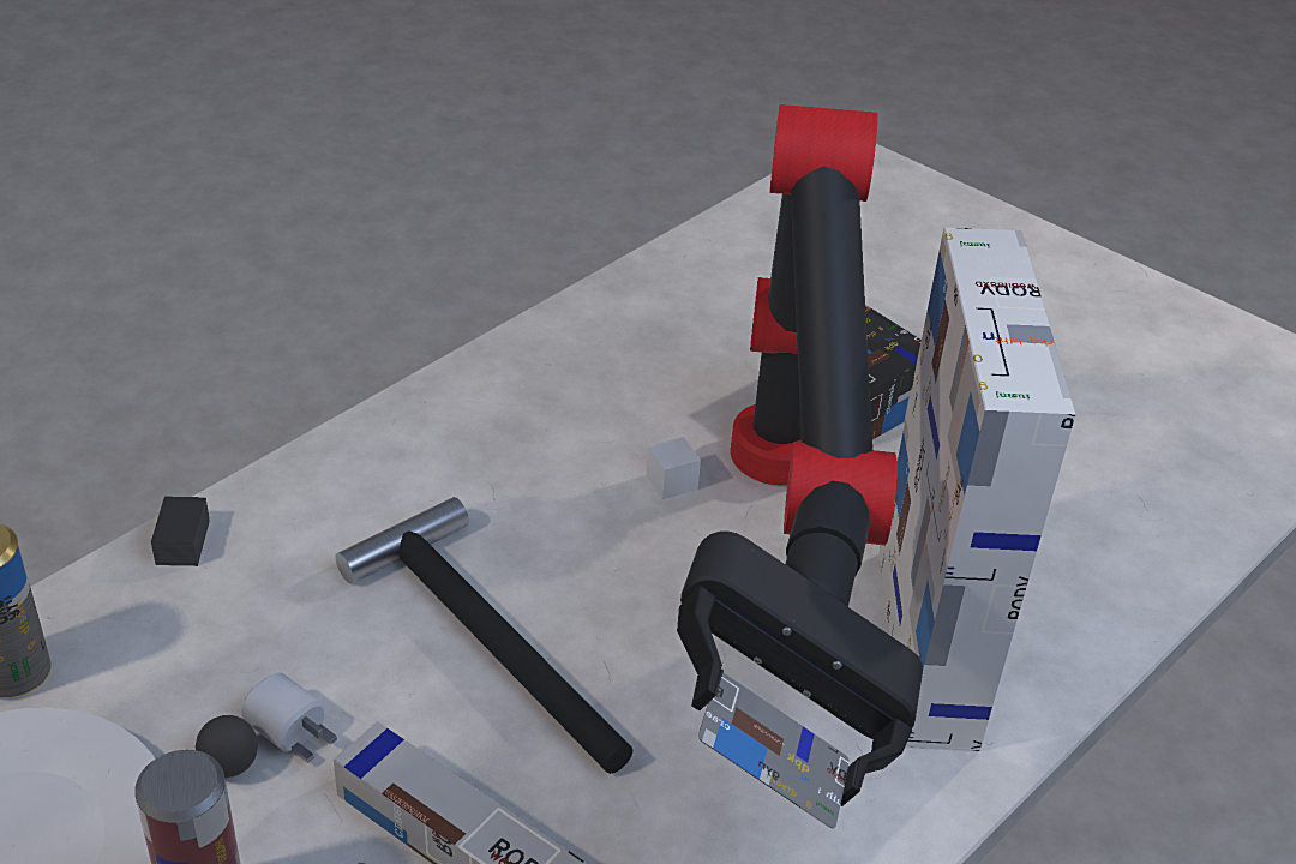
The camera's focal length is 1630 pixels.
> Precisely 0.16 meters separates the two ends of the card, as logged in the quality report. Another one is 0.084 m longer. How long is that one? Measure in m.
0.244 m
